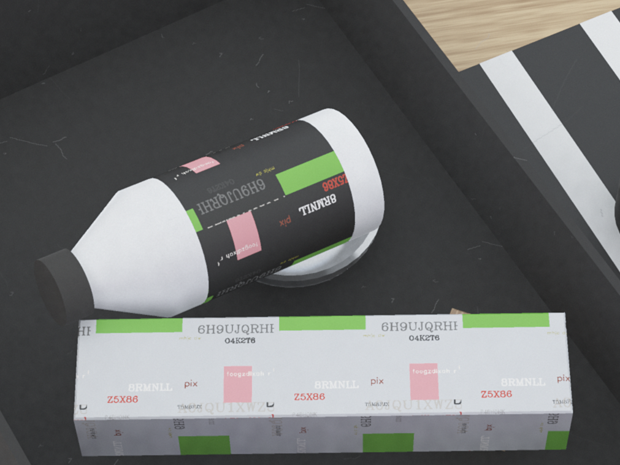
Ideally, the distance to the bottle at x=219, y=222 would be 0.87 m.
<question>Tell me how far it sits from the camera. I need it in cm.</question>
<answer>92.3 cm</answer>
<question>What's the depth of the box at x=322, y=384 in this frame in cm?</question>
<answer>90.7 cm</answer>
